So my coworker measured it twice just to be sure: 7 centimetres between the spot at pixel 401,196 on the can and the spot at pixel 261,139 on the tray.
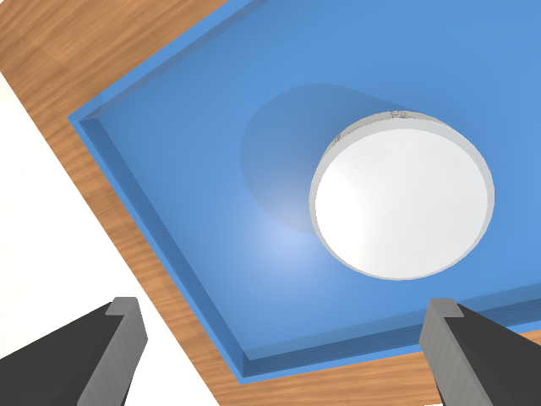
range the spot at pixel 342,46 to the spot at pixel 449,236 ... 9 centimetres
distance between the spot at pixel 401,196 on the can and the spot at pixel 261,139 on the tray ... 7 centimetres
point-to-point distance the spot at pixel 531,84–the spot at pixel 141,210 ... 19 centimetres
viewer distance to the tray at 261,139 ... 16 centimetres
